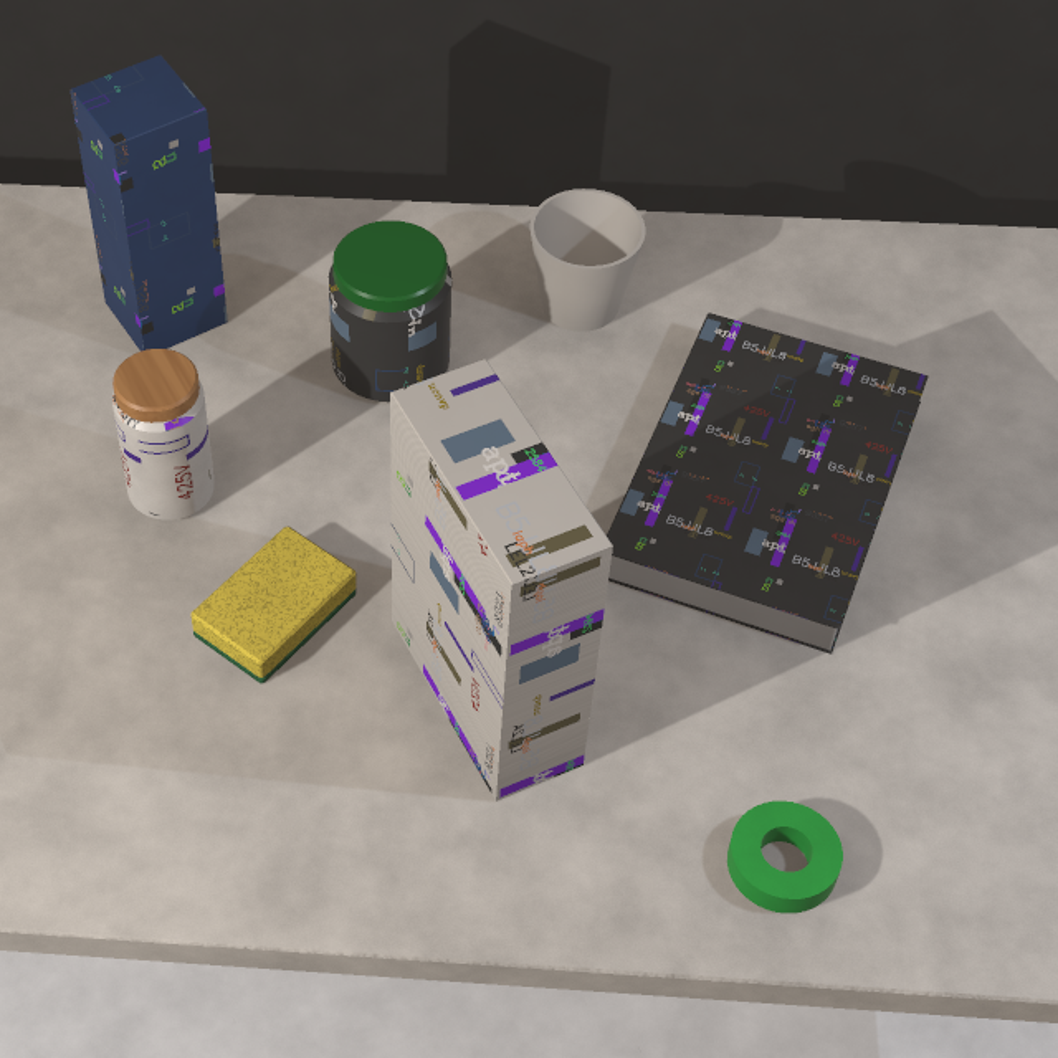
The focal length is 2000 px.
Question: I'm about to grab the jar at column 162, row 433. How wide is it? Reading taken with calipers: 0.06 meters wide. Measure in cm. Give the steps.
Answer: Real size ≈ 6.0 cm, as given
No estimate is needed, so the answer is 6.0 cm.
